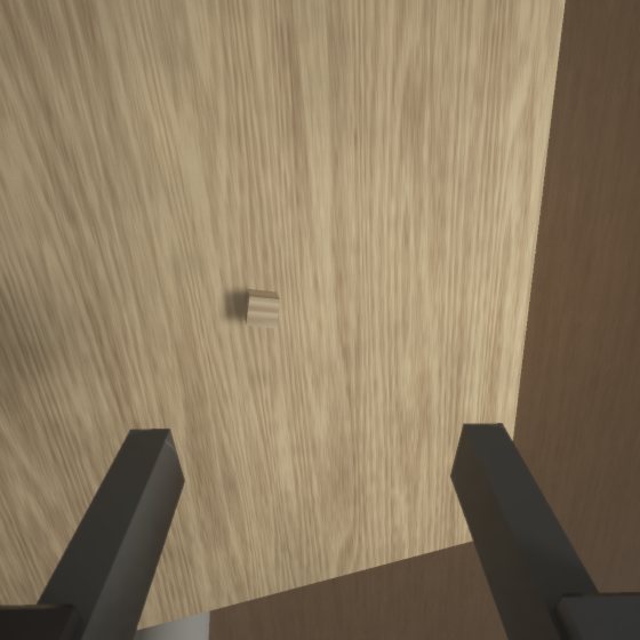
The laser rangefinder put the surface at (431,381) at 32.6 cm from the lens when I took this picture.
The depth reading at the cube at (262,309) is 25.4 cm.
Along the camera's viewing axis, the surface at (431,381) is 32.6 cm out.
